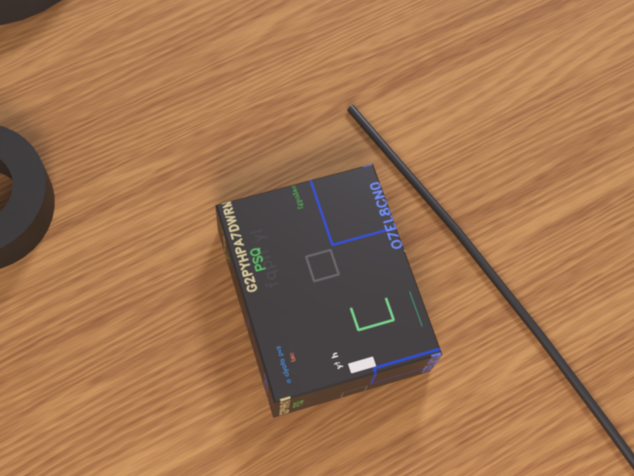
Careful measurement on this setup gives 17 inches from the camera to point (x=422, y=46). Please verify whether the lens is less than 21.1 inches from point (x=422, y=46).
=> Yep.
